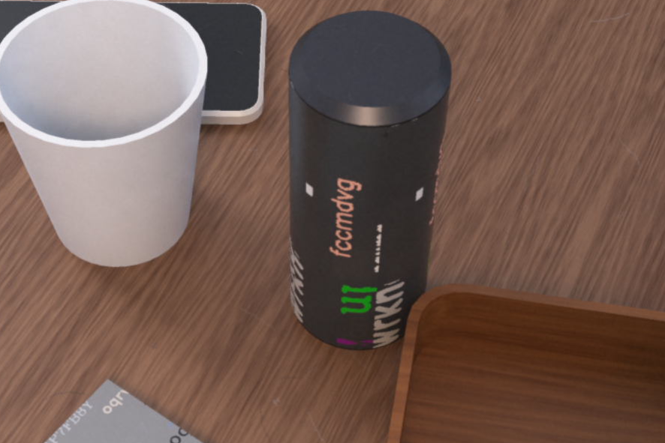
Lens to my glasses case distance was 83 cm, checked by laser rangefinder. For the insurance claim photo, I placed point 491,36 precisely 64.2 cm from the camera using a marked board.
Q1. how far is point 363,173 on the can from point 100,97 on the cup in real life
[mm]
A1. About 159 mm.

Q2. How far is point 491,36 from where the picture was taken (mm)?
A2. 642 mm.

